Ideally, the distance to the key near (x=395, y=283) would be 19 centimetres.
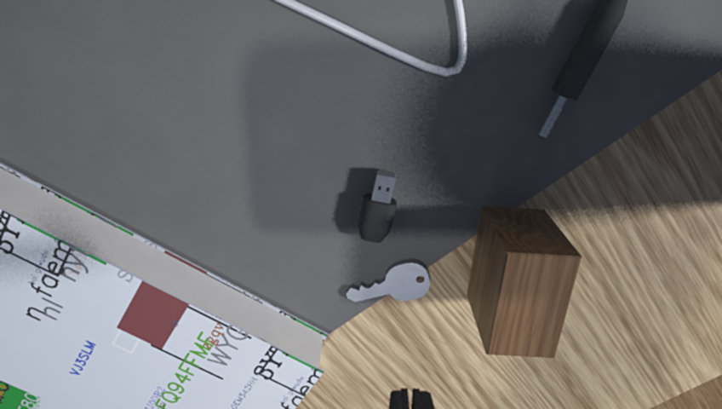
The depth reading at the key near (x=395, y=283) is 23.2 centimetres.
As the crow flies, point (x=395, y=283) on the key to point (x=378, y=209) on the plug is 4.2 centimetres.
